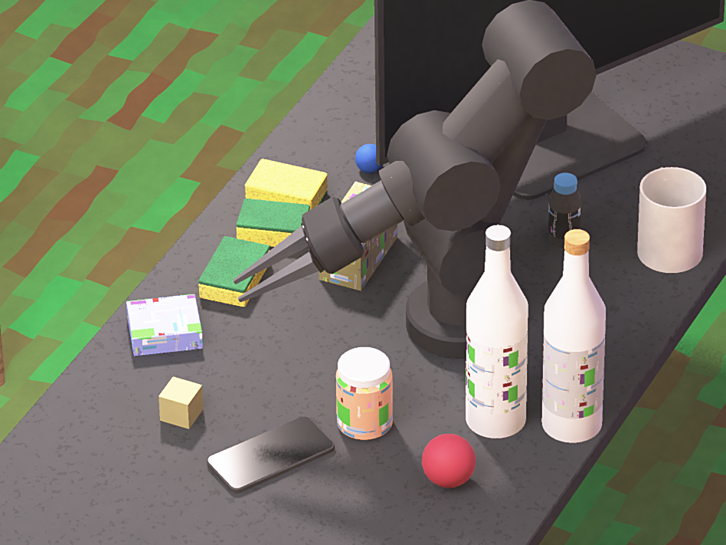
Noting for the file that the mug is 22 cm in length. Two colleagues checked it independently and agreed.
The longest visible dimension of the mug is 22 cm.
